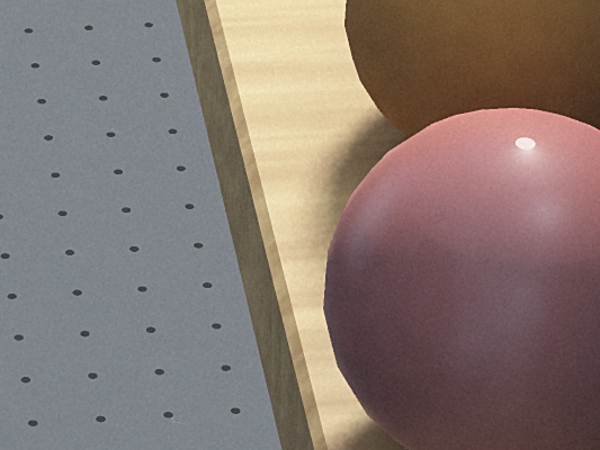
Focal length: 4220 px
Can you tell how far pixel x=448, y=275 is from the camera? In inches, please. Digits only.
28.6
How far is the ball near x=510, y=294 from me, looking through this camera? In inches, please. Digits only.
28.5
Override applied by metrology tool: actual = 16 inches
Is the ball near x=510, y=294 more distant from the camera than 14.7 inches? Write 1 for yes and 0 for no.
1
